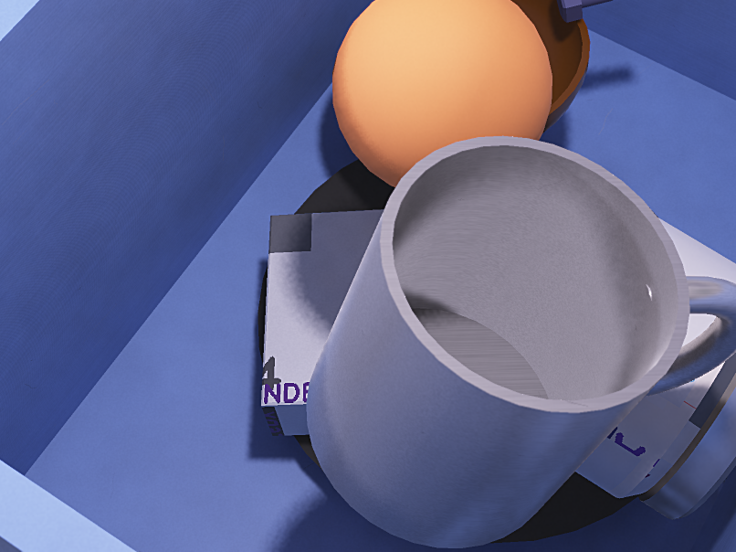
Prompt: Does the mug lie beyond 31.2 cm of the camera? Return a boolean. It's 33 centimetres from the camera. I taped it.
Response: True

